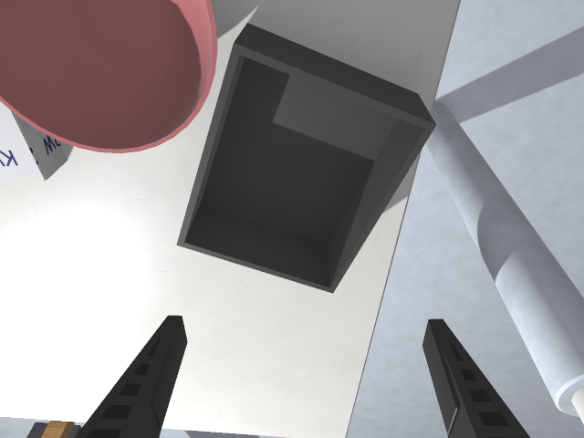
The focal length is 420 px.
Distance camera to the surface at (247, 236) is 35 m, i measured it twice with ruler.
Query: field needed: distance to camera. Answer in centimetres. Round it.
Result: About 35 cm, going by the photo. Is 35 m a typo?
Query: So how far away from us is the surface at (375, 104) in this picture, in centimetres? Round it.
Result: 25 cm.
